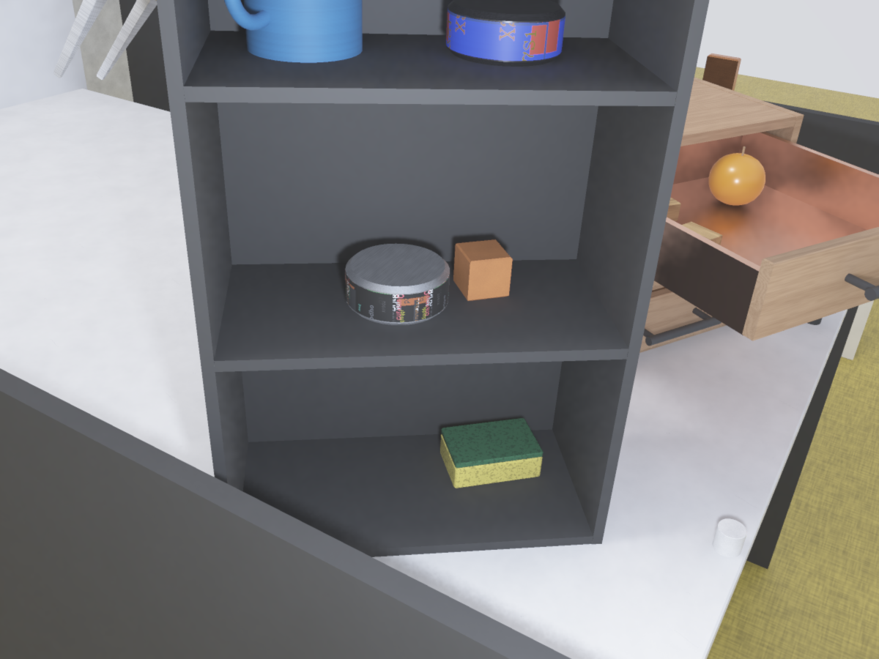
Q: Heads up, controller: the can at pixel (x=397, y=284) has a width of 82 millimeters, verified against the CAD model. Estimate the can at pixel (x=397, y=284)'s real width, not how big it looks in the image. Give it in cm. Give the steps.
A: True size ≈ 8.2 cm, as given
No estimate is needed, so the answer is 8.2 cm.
